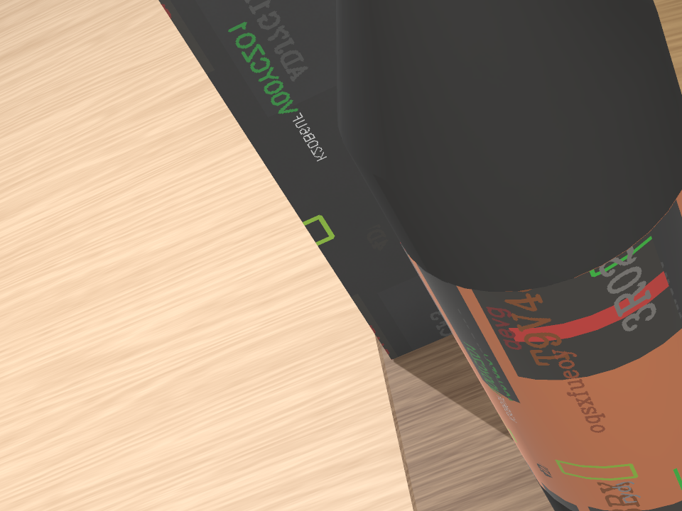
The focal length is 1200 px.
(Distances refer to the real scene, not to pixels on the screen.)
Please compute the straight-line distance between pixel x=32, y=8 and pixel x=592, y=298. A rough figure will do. roughly 92 in
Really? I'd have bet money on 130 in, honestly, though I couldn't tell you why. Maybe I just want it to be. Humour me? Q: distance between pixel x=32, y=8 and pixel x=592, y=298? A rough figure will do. Somewhere around 92 in.
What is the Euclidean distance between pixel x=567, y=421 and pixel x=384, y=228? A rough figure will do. Around 5 in.
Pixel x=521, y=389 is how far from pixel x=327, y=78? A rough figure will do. Roughly 5 in.
